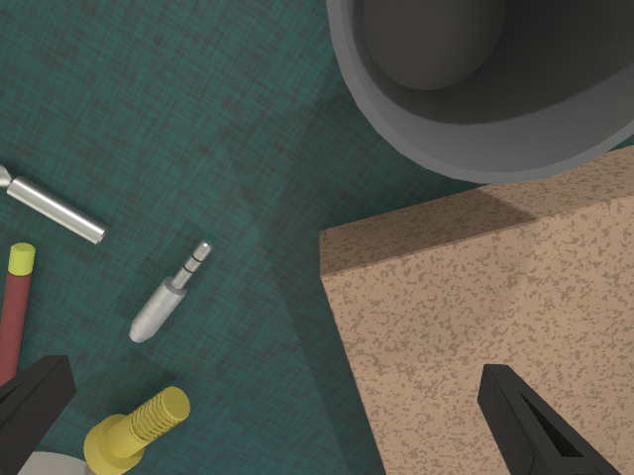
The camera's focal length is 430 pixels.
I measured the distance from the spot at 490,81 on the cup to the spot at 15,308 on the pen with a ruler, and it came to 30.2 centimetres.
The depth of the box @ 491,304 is 21.3 centimetres.
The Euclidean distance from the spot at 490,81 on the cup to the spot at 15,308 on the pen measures 30.2 centimetres.
